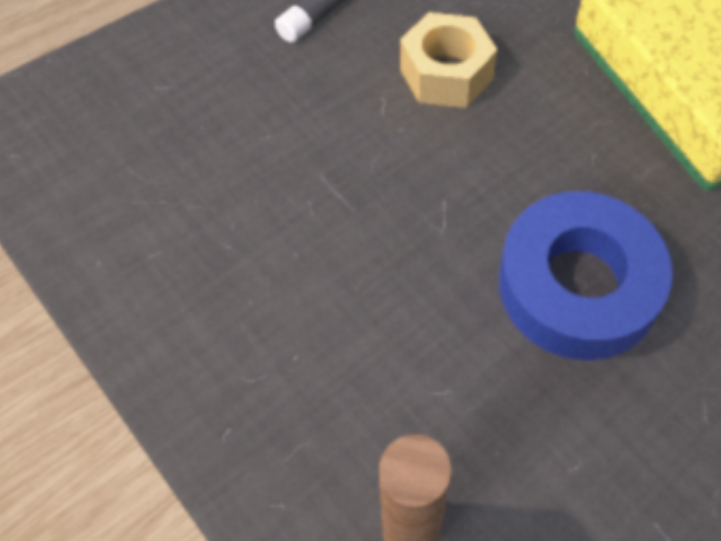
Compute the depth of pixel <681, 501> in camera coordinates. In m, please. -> 0.3
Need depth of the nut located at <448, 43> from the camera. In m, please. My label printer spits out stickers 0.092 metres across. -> 0.399
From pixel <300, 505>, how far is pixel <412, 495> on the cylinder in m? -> 0.08
